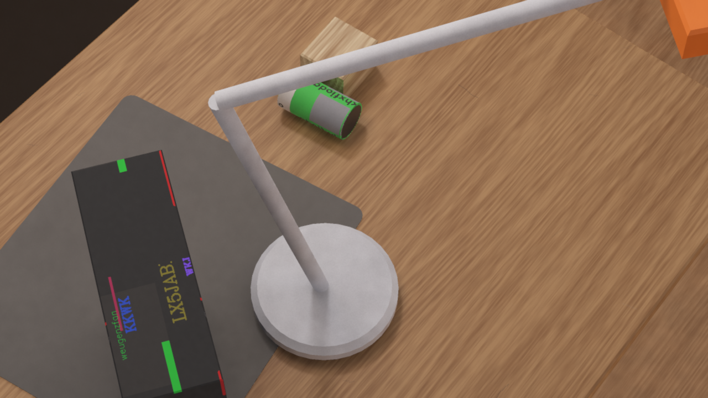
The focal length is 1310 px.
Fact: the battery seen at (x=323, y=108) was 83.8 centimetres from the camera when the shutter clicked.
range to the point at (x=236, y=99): 59.7 centimetres.
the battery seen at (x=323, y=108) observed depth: 83.8 centimetres.
